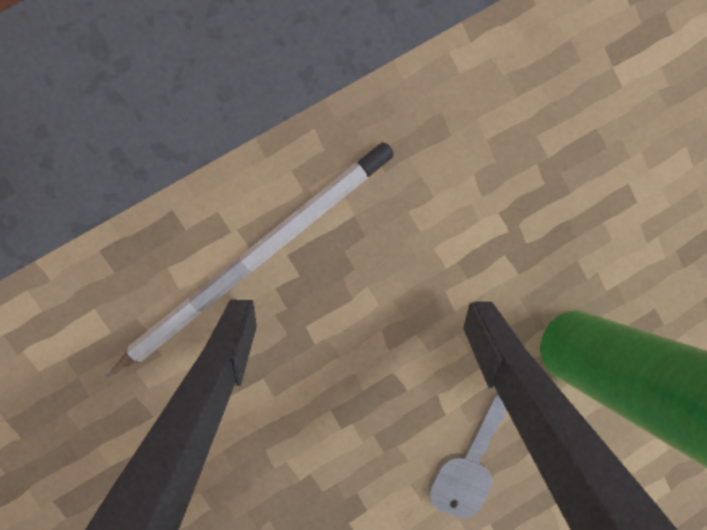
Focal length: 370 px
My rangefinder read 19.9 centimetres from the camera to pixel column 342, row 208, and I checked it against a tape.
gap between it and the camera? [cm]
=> 19.9 centimetres
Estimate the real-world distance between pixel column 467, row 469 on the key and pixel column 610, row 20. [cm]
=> Around 26.9 centimetres
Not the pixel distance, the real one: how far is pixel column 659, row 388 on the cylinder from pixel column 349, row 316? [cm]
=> Around 13.6 centimetres
